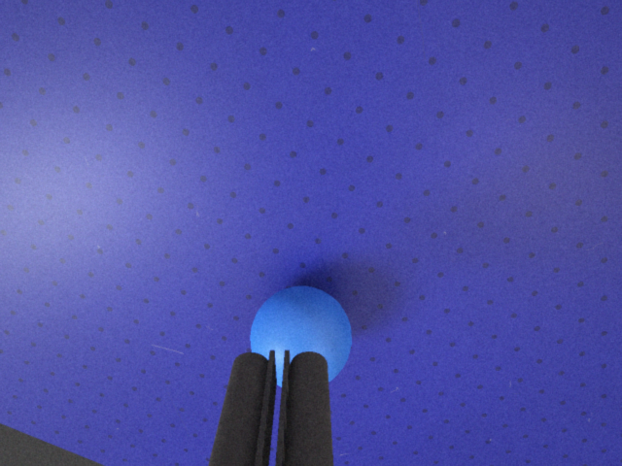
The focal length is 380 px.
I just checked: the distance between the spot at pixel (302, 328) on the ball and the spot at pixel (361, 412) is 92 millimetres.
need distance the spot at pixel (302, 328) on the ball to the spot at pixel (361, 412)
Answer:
92 millimetres
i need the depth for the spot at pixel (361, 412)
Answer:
roughly 205 millimetres
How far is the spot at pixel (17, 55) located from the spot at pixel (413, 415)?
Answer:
roughly 243 millimetres
